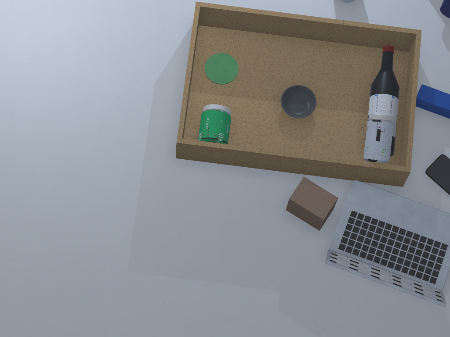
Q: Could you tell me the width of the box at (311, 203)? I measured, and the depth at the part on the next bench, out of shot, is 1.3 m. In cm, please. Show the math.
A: Distance from the camera ≈ 356.3 cm
Opposite edges: (293, 192), (329, 214)
Size in pixels = √((329 - 293)² + (214 - 192)²) = 42 px
Focal length ≈ 1410 px
Real size = distance from the camera · size in pixels / focal length = 356.3 · 42 / 1410 = 10.6 cm
